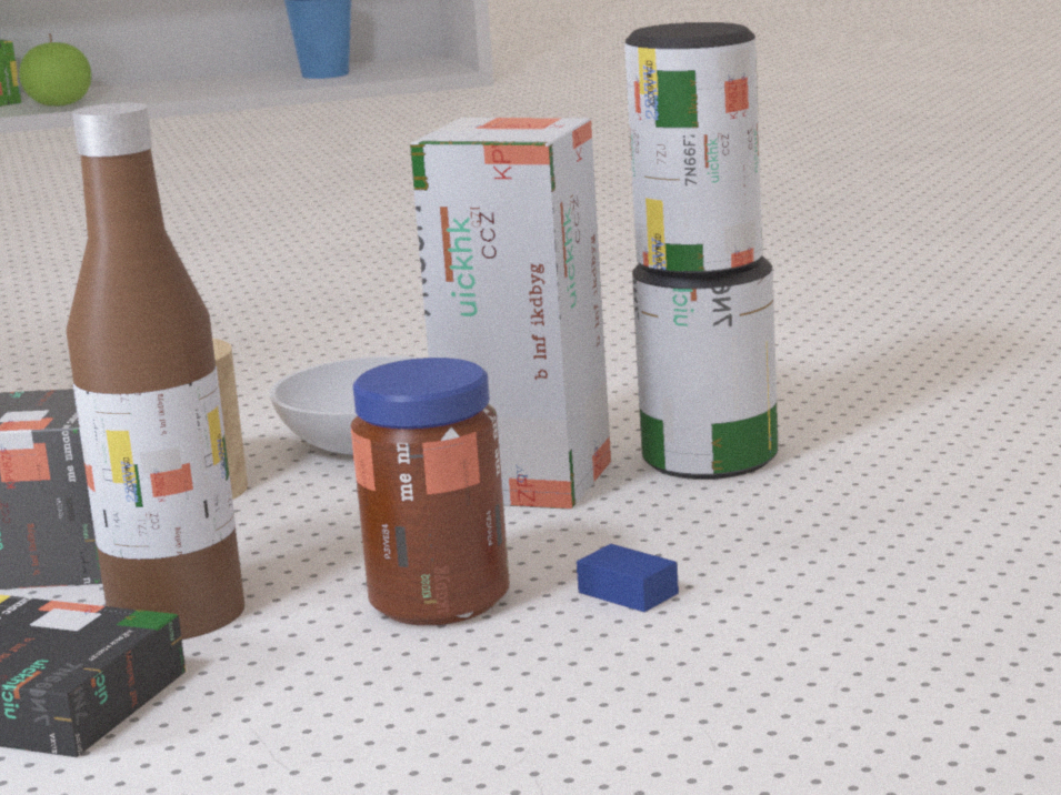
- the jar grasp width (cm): 6.2
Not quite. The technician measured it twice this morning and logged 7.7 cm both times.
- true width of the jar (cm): 7.7
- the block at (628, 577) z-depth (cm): 106.4
